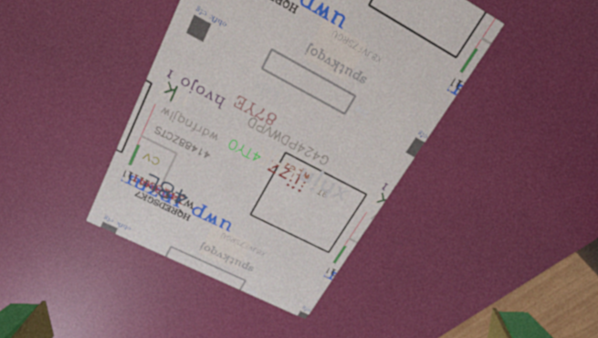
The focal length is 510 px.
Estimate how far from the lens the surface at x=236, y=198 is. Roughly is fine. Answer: The surface at x=236, y=198 sits about 42 cm away.
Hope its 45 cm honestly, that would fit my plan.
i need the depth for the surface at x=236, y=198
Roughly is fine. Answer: The camera is 42 cm from the surface at x=236, y=198.
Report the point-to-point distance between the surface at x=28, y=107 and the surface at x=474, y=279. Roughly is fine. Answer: Estimated: 39 cm.
